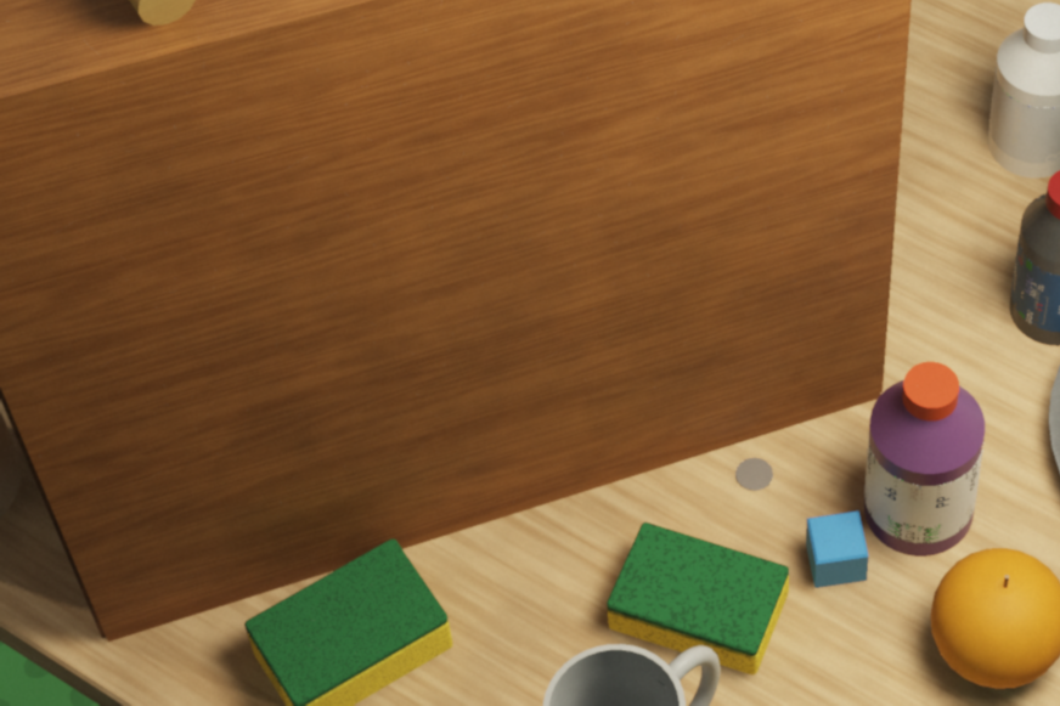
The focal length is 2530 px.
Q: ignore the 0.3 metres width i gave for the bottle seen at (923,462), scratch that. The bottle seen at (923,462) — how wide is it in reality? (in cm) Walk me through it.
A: Distance ≈ 138.4 cm
Edge pixels: (868, 452), (980, 466)
Size in pixels = sqrt((980 - 868)^2 + (466 - 452)^2) = 113 px
Physical size = distance * size in pixels / focal length = 138.4 * 113 / 2530 = 6.2 cm
